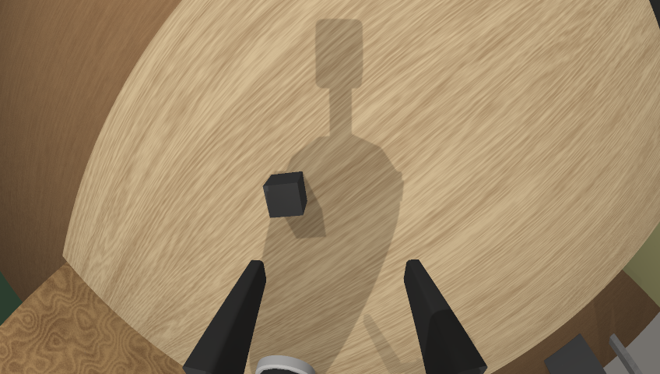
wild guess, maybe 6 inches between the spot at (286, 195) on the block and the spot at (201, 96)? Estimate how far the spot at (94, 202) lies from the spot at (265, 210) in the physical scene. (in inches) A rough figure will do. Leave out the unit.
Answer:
10
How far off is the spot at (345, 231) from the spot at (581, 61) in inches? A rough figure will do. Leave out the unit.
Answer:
12
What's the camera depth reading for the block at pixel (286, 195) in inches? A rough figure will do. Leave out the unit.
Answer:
8
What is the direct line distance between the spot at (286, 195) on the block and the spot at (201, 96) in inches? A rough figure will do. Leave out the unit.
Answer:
5
